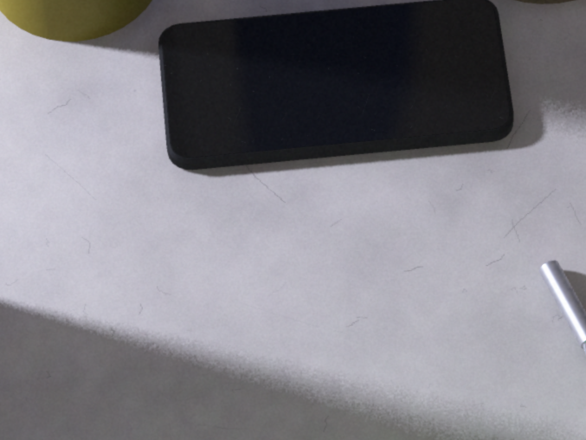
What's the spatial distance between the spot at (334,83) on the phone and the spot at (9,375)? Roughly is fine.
7 in
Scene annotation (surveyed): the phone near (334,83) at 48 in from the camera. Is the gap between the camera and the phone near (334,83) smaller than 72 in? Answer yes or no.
yes
